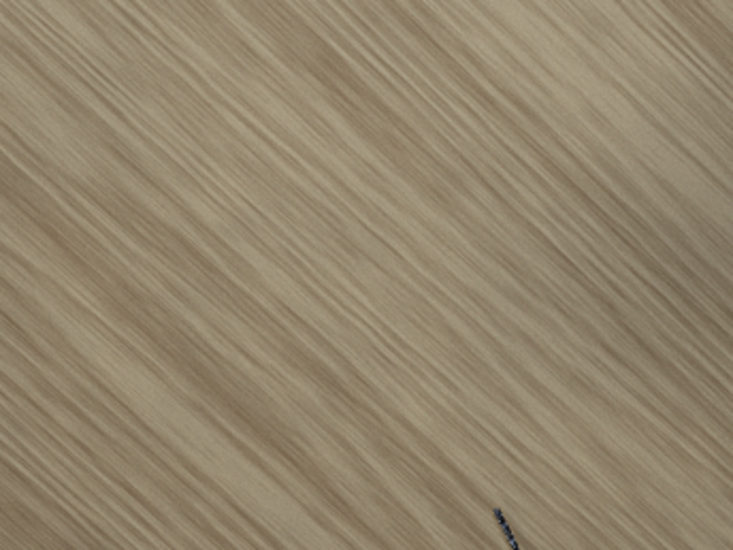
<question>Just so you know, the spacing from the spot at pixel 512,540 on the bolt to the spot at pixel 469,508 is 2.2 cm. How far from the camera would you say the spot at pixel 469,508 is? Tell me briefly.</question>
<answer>It's 28 cm away.</answer>
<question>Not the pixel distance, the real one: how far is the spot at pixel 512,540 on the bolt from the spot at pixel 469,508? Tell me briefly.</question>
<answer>I'll go with the given 2.2 cm.</answer>
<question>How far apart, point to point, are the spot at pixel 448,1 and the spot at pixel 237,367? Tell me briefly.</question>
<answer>17.1 cm</answer>
